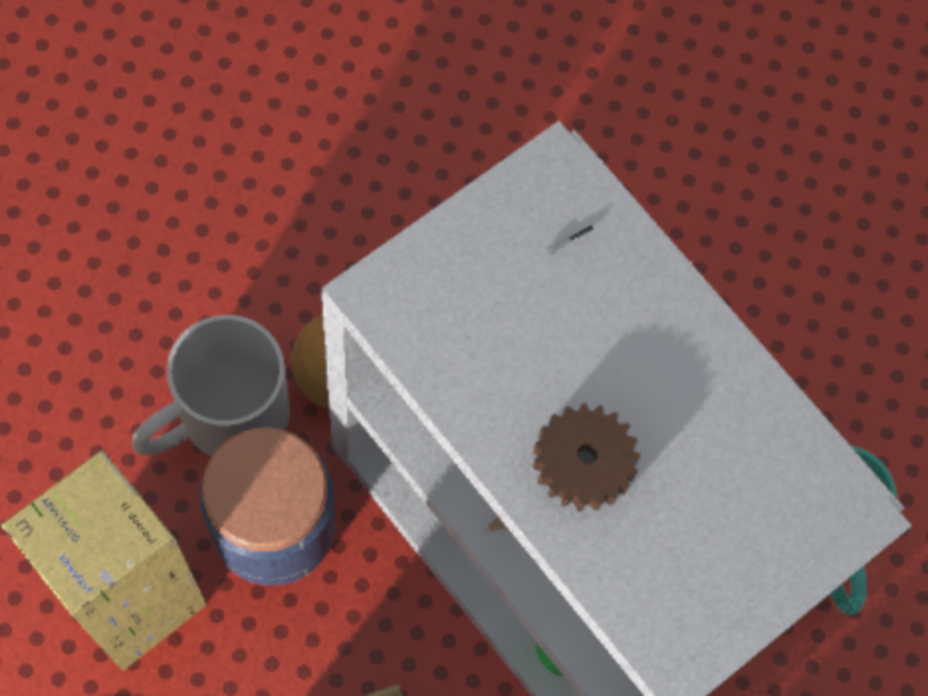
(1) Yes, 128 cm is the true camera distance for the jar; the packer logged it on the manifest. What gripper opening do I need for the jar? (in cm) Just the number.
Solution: 10.2
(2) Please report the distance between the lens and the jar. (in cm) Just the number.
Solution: 128
